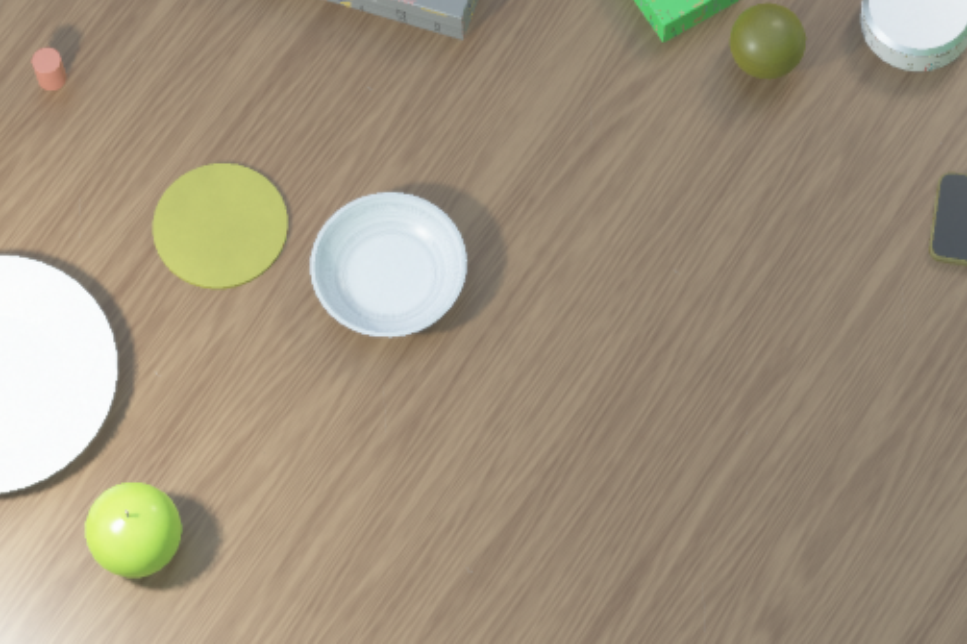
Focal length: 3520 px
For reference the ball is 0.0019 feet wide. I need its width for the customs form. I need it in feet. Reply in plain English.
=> Roughly 0.2 feet. The 0.0019 feet figure must have the wrong number or unit.
